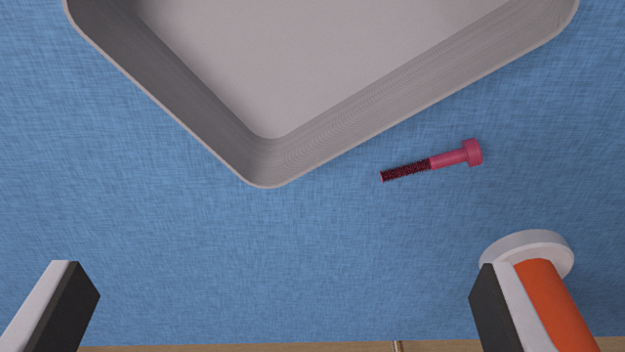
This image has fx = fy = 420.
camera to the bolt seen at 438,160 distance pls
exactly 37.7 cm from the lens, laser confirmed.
37.7 cm
